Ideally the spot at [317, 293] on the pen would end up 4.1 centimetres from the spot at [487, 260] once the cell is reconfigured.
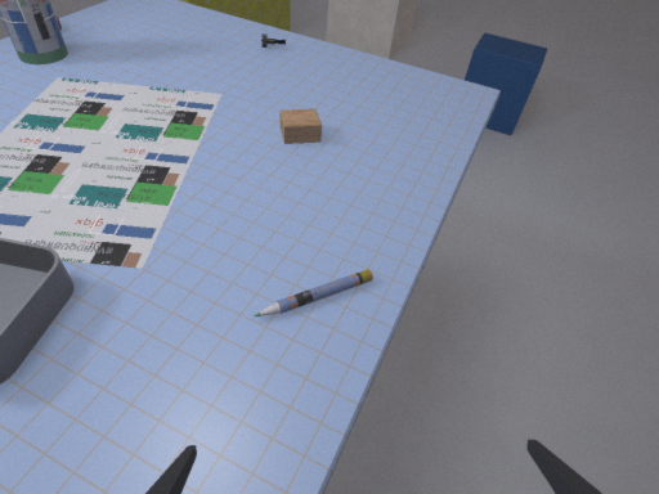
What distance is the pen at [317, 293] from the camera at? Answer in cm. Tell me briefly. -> Roughly 35.2 centimetres from the viewpoint.
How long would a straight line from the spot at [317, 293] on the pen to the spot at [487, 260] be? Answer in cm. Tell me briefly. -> 114.1 centimetres or so.
